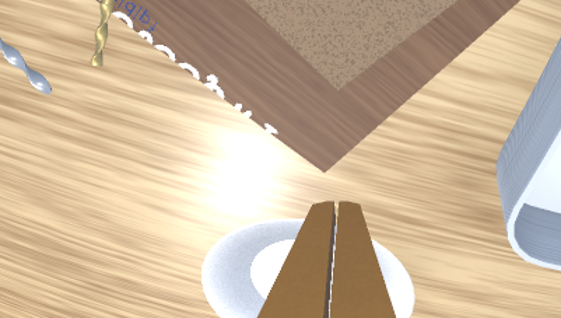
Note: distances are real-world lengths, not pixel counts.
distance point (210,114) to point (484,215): 20 cm.
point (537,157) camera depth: 32 cm.
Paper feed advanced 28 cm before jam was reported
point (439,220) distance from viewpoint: 42 cm.
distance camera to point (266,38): 36 cm.
